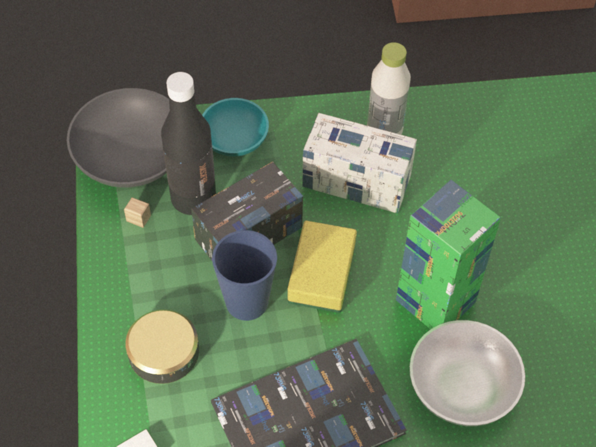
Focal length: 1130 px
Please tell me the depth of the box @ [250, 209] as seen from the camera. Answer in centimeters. ~138 cm
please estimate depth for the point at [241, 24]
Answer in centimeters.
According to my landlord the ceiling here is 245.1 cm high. ~256 cm
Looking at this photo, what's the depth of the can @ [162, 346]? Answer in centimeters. ~132 cm
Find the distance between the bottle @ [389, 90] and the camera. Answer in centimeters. ~144 cm
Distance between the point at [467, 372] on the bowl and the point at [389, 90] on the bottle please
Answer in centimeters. ~37 cm
